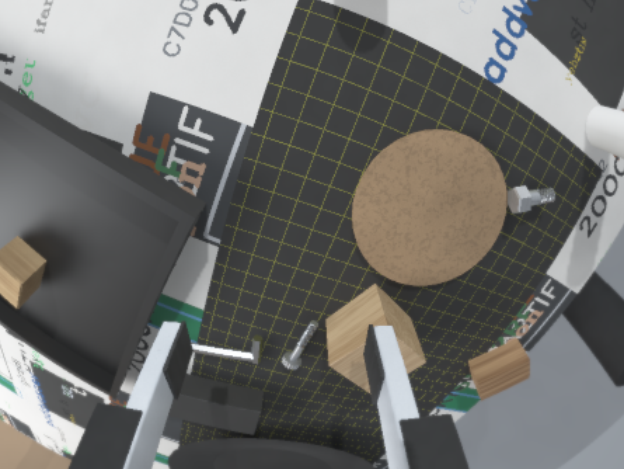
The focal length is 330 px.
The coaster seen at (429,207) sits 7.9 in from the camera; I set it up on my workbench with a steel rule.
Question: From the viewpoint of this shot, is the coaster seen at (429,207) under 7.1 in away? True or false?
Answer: False.

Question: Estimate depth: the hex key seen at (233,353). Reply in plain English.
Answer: The camera is 10 in from the hex key seen at (233,353).

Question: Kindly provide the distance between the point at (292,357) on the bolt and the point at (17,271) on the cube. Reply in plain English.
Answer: It comes to 9.2 in.

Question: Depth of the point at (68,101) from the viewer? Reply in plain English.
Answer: 6.6 in.

